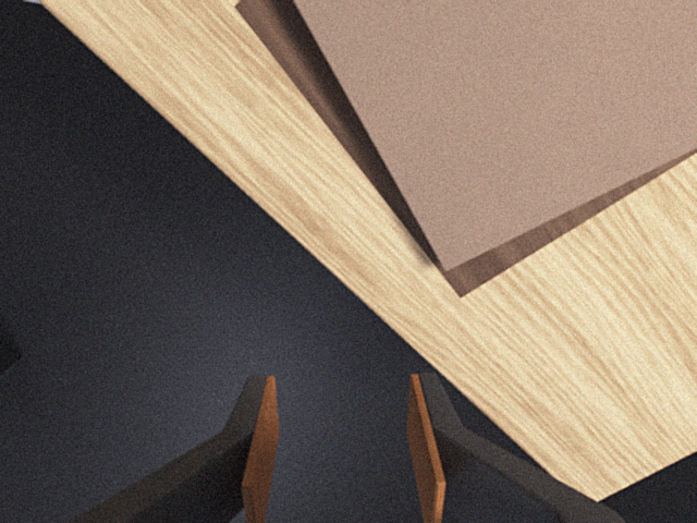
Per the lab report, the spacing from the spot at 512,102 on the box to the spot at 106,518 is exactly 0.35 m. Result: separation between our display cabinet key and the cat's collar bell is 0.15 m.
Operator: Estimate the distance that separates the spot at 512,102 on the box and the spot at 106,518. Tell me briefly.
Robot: The answer is 0.35 m.
